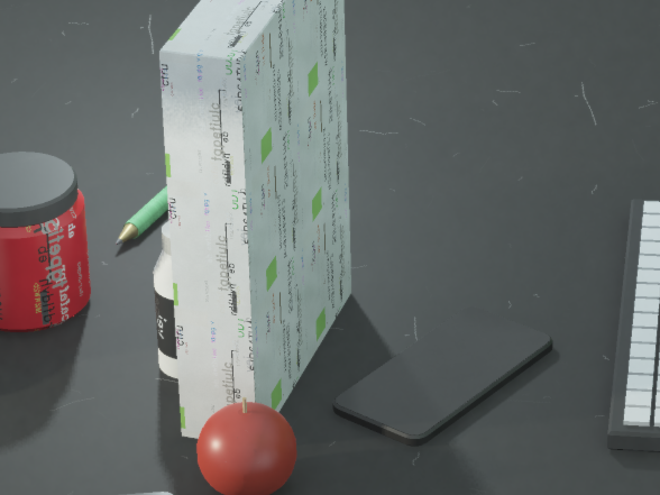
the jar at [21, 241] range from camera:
2.04 metres
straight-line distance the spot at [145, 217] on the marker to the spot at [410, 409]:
0.31 metres
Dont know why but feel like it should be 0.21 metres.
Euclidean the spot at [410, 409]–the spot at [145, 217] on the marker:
0.31 metres
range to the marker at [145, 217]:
2.19 metres
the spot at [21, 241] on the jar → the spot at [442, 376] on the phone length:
0.29 metres
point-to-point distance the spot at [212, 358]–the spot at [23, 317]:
0.19 metres
